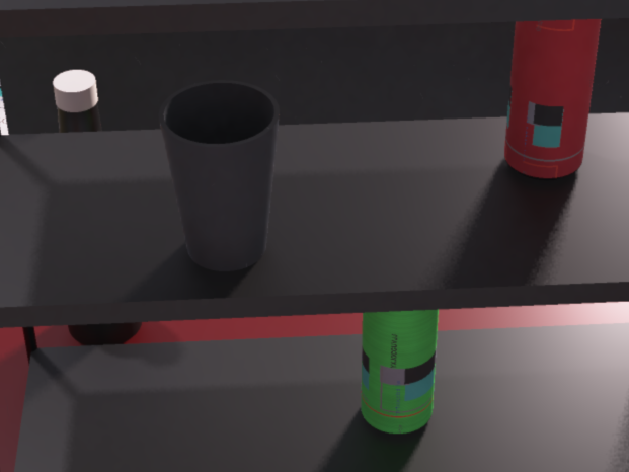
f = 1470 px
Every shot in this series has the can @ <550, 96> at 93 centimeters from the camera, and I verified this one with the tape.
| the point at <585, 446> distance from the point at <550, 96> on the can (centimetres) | 27.7 |
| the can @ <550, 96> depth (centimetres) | 93 |
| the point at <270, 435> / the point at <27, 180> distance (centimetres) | 25.8 |
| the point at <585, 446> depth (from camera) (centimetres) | 105.9 |
